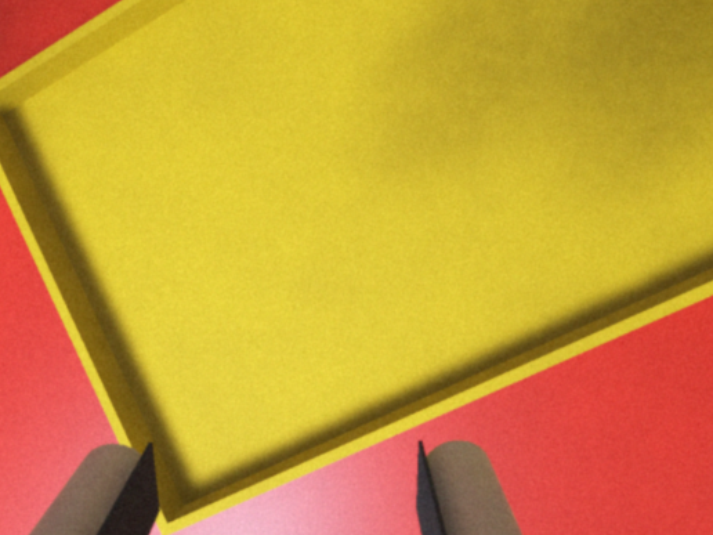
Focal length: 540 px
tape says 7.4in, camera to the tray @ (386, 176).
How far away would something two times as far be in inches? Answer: 14.8
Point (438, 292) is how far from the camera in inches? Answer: 7.4
